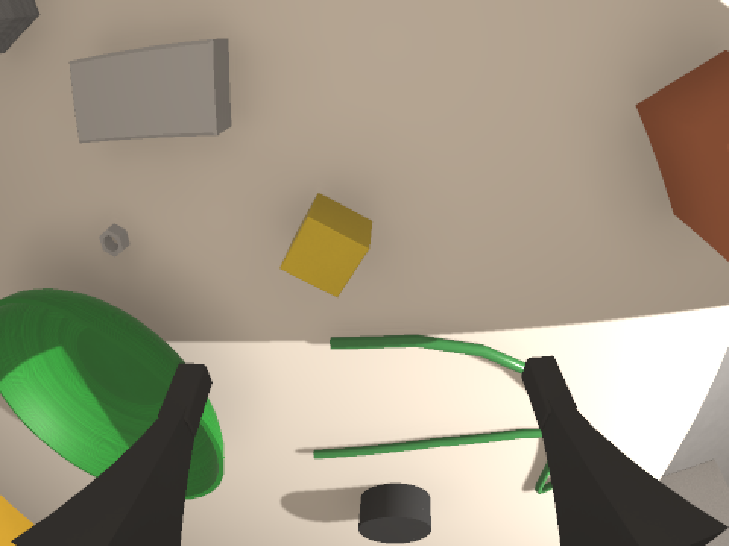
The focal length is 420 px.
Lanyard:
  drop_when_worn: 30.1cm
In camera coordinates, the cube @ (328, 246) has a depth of 14.6cm.
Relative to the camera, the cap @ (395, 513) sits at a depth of 24.8cm.
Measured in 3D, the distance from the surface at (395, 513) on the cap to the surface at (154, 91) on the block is 27.3cm.
